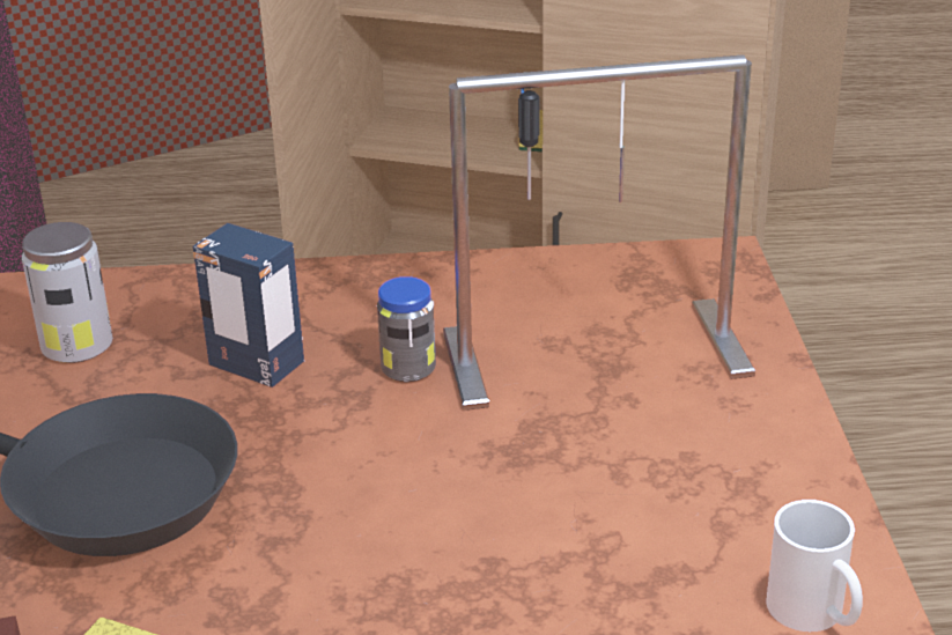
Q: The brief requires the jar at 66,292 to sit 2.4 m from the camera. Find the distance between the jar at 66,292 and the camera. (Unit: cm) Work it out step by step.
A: Actual size ≈ 8.2 cm
Edges: (30, 299), (101, 285)
Apparent size = √((101 − 30)² + (299 − 285)²) = 72 px
Focal length ≈ 1500 px
Distance = focal length × actual size / apparent size = 1500 × 8.2 / 72 = 170.8 cm
